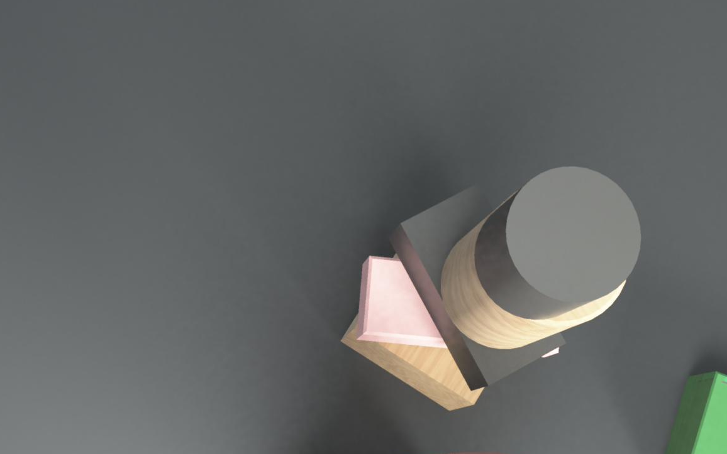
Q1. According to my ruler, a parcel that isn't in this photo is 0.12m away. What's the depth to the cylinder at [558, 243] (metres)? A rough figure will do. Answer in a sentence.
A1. It's 0.37m away.

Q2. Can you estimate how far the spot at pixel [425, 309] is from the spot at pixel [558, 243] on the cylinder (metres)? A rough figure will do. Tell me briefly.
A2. Close to 0.15m.

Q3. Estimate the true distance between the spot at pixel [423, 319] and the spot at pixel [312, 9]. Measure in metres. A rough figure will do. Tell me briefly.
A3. Approximately 0.16m.

